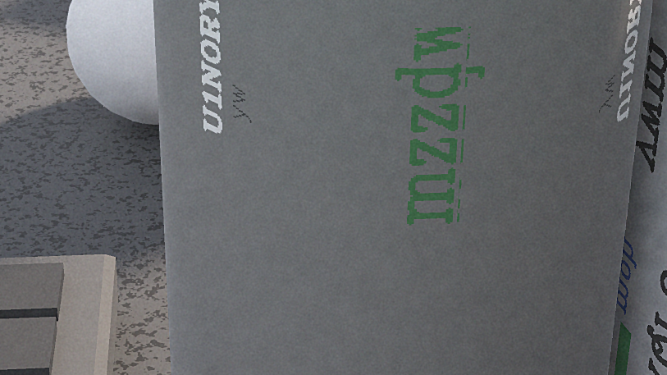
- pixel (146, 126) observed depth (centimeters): 38.4
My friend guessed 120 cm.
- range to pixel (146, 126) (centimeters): 38.4
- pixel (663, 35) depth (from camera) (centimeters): 23
